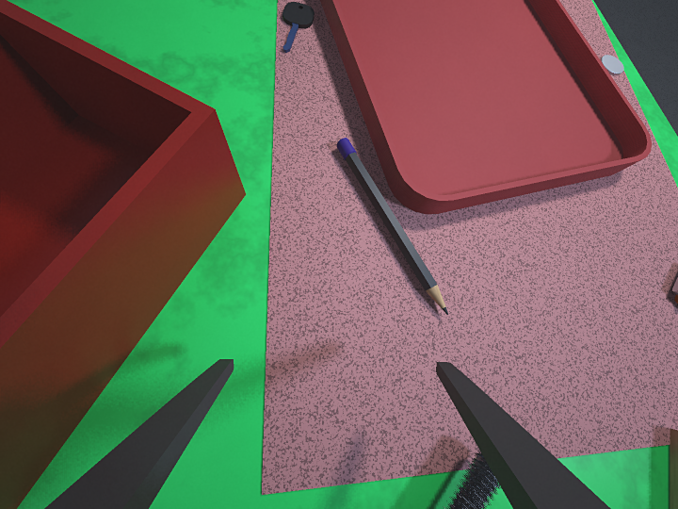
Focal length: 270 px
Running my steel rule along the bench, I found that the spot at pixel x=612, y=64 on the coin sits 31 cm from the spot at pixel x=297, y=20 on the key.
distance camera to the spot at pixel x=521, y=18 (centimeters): 27
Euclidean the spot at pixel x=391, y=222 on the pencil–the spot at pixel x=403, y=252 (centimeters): 2
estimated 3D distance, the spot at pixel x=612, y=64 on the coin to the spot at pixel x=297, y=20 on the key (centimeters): 31
